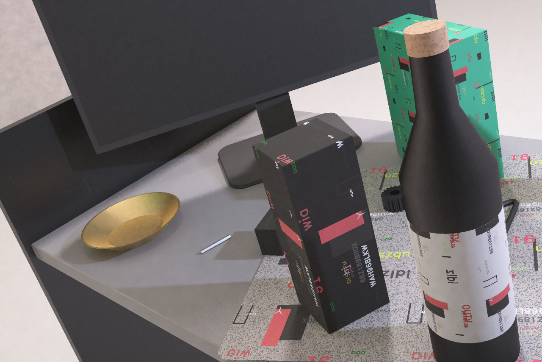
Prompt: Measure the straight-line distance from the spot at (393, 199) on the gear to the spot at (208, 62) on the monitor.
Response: Somewhere around 14.4 inches.

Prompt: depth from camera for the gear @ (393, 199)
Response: It's about 32.7 inches away.

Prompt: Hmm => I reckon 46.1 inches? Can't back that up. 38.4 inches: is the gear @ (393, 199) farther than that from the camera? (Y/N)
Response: N

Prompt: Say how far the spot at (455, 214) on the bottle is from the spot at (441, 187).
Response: It comes to 0.9 inches.

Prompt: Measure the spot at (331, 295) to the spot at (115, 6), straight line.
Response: The distance is about 21.4 inches.

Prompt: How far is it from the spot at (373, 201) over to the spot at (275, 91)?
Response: Estimated: 10.7 inches.

